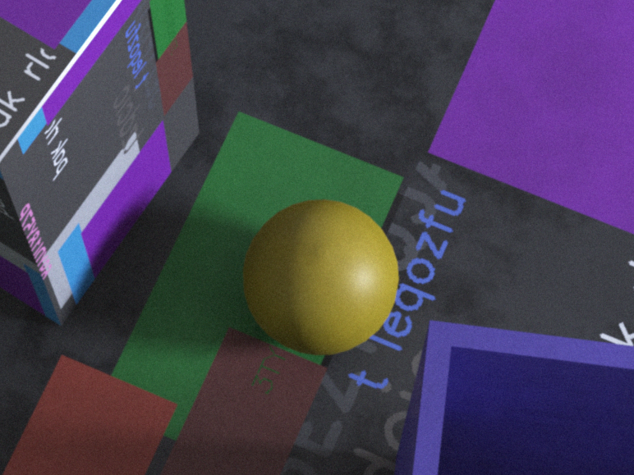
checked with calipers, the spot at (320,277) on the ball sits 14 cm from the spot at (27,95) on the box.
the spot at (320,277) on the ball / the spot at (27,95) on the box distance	14 cm.
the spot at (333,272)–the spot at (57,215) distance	9.7 cm.
